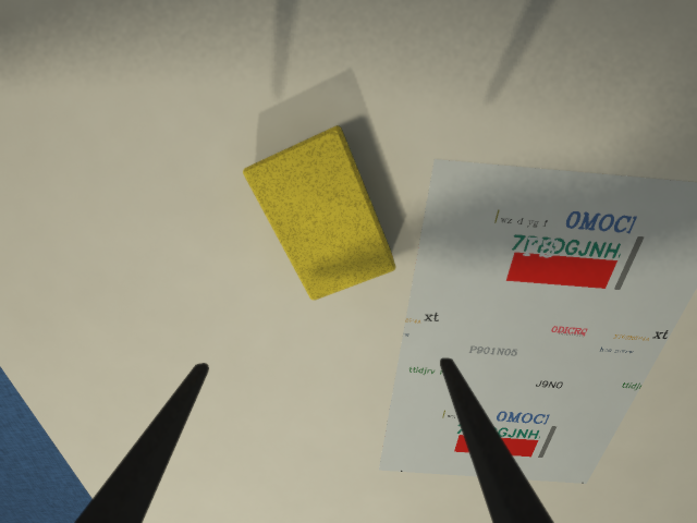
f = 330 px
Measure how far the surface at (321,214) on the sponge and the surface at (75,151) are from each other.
Roughly 164 mm in a straight line.

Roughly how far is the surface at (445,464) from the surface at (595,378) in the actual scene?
approx 157 mm

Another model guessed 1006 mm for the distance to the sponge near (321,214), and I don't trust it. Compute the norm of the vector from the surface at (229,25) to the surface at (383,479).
roughly 395 mm

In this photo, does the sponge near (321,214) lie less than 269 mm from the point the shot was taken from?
yep

